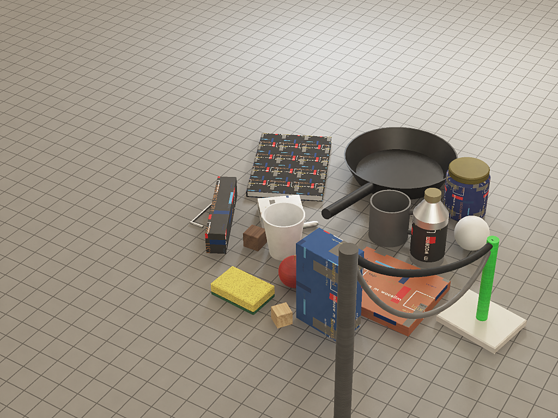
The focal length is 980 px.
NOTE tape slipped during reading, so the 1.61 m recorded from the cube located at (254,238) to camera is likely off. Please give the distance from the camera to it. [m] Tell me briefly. The depth is 1.86 m.
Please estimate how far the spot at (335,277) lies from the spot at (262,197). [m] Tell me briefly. Roughly 0.47 m.
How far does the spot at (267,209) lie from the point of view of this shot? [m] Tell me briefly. It's about 1.84 m away.
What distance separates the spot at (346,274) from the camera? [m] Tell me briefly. 1.27 m, roughly.
